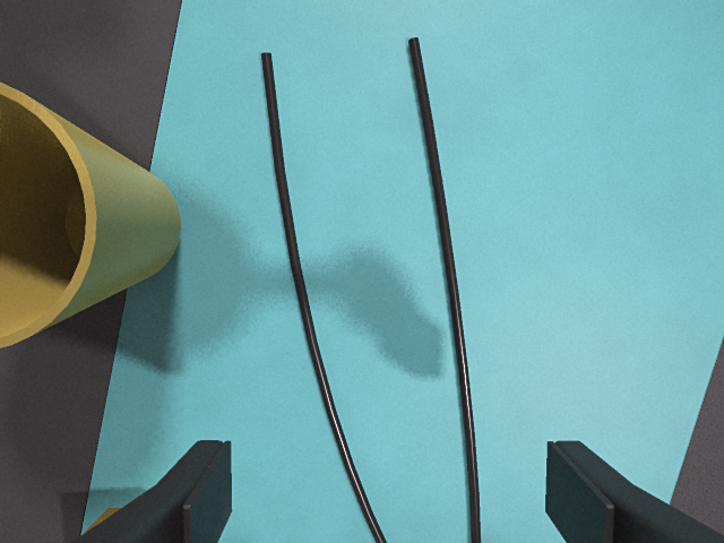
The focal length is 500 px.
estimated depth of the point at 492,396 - 23.7 centimetres
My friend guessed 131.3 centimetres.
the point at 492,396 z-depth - 23.7 centimetres
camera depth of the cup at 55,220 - 22.4 centimetres
